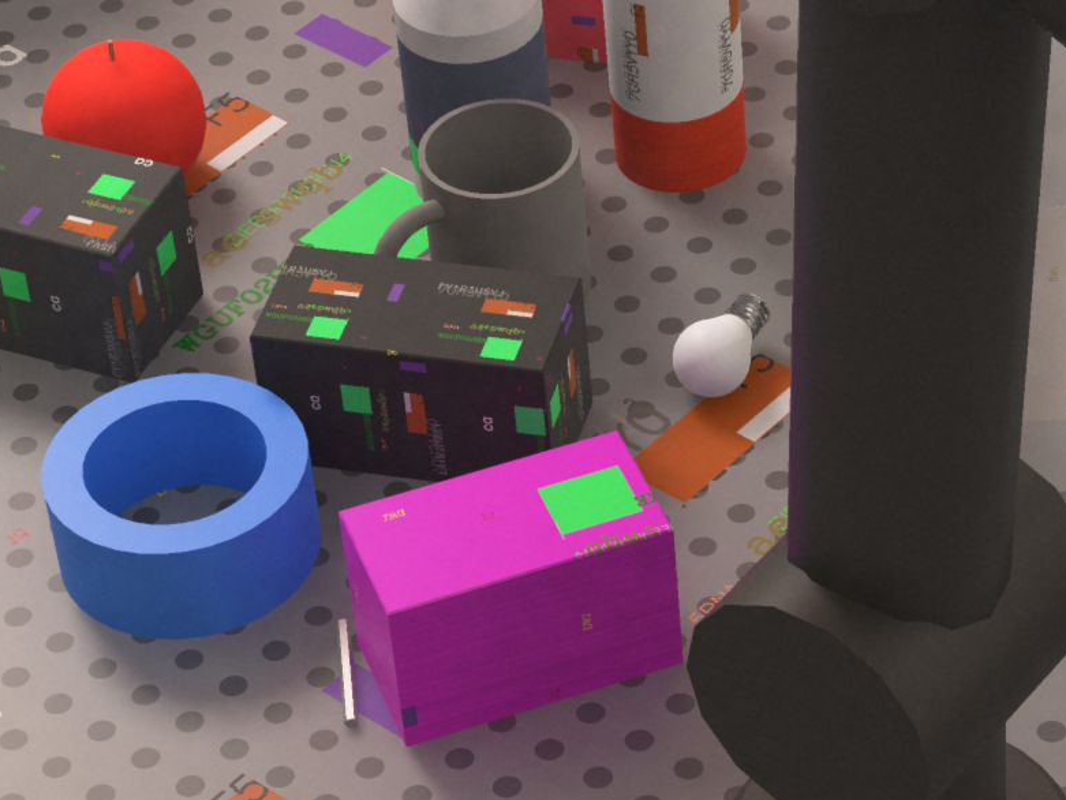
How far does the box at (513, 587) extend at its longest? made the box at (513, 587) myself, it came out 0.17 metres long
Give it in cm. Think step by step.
Actual size = 17.0 cm (your figure)
There's nothing to calculate: the length is 17.0 cm.
